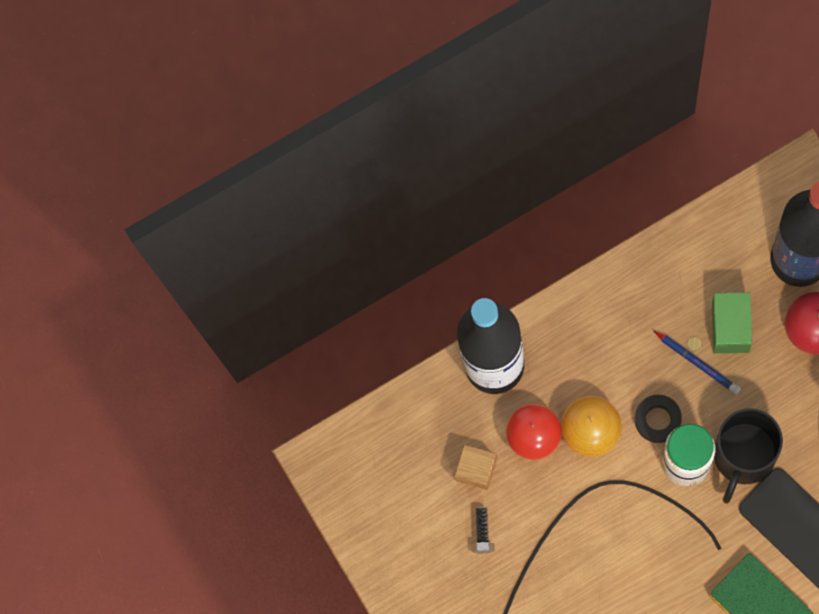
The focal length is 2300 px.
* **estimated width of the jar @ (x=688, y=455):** 0.06 m
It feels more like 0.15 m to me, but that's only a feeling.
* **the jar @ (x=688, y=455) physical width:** 0.06 m
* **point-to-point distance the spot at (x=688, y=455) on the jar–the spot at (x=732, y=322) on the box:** 0.2 m
